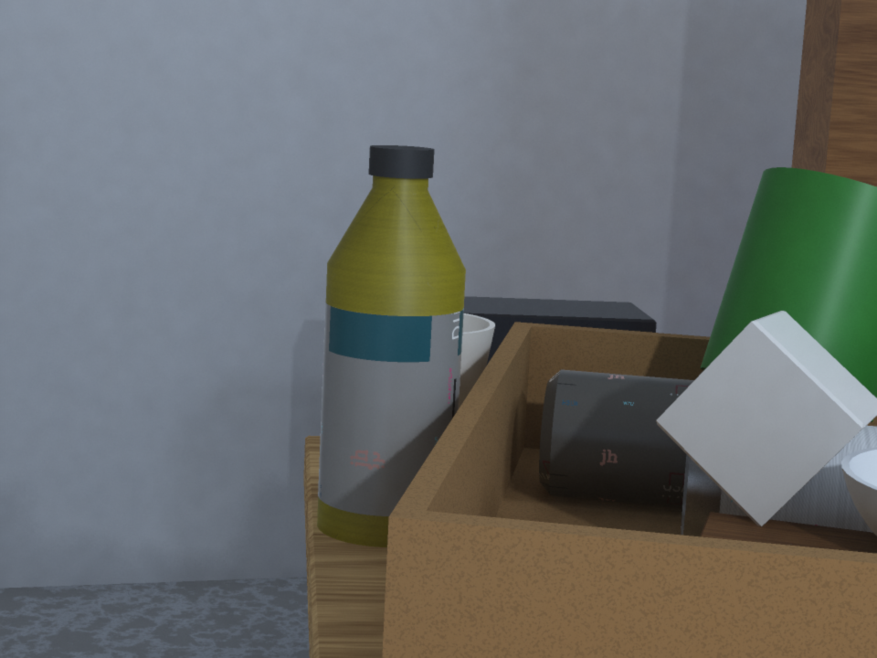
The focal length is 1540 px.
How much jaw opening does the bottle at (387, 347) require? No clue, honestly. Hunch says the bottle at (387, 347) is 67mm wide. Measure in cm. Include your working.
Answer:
Depth: about 71.7 cm
Edges: (324, 343), (460, 349)
Apparent size = sqrt((460 - 324)^2 + (349 - 343)^2) = 136 px
Real size = depth * apparent size / focal length = 71.7 * 136 / 1540 = 6.3 cm
